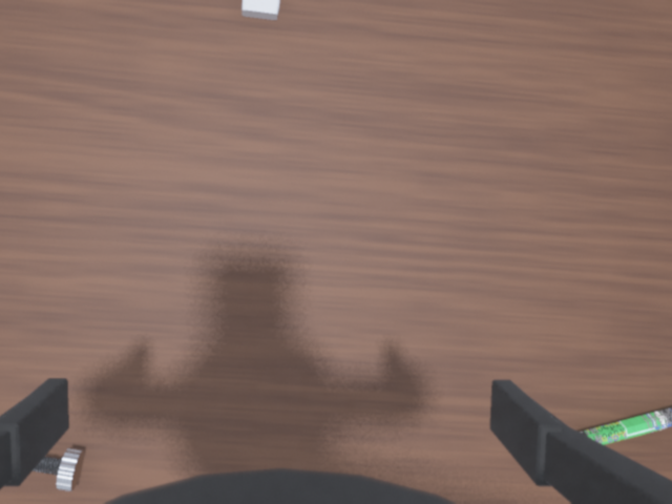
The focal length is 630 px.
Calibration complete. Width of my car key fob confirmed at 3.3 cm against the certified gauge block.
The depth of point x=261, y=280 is 31.7 cm.
